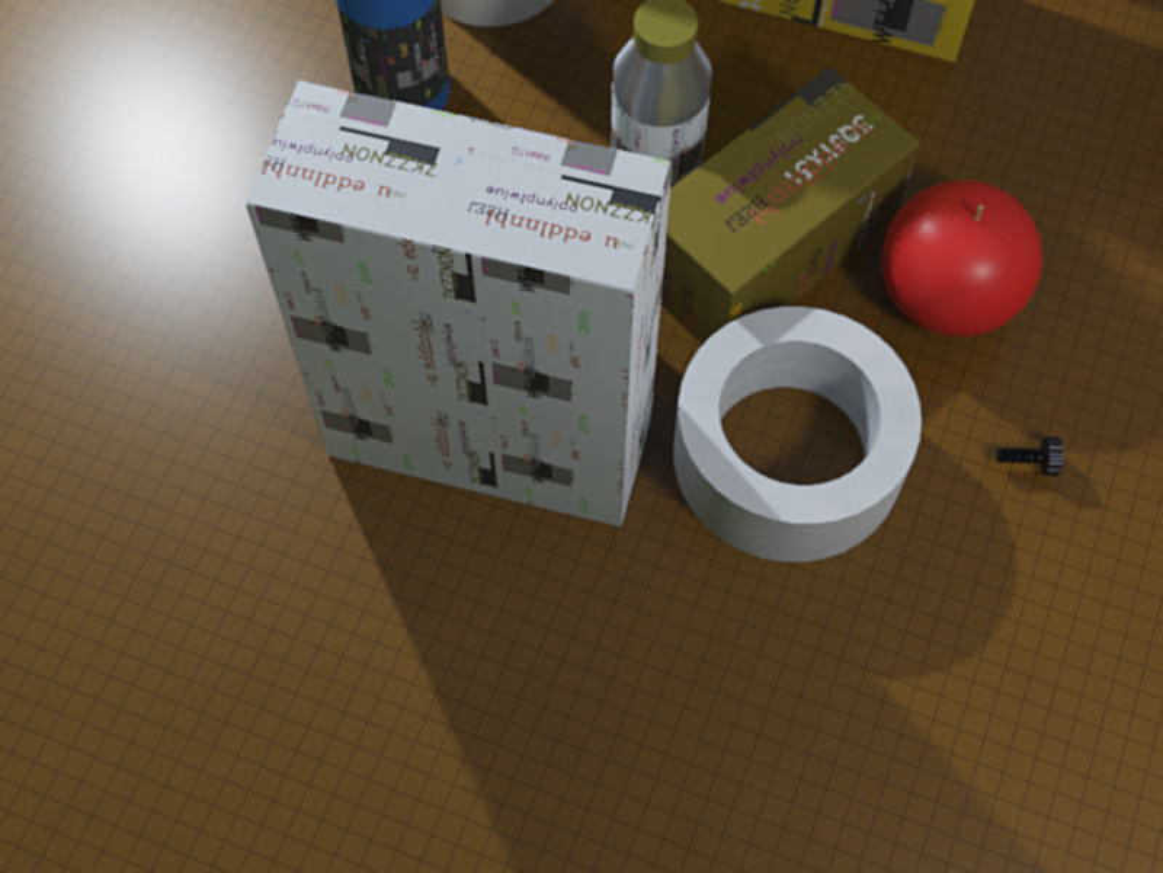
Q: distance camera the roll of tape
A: 80.1 centimeters
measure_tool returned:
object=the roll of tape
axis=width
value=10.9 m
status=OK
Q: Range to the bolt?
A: 79.4 centimeters
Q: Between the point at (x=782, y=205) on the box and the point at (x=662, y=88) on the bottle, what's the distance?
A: 8.1 centimeters
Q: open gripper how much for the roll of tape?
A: It looks closer to 10.9 centimeters, so I'd double-check that 10.9 m.
